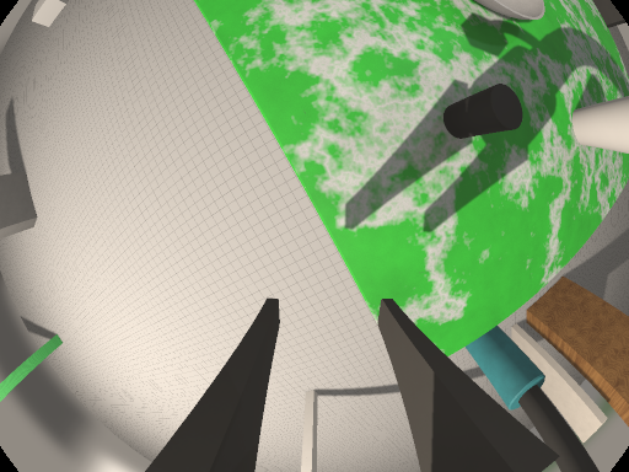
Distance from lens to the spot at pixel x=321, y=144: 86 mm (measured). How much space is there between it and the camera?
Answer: 86 mm
